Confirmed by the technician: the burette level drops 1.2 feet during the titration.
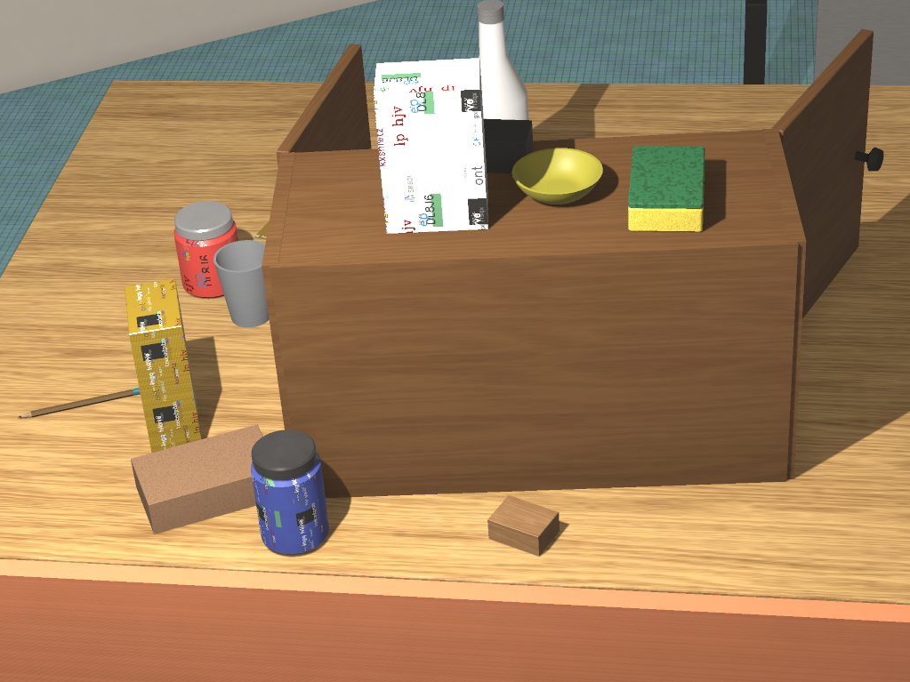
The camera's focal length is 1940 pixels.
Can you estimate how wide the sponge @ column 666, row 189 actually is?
It's about 0.2 feet across.
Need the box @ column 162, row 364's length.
Looks like 0.6 feet.
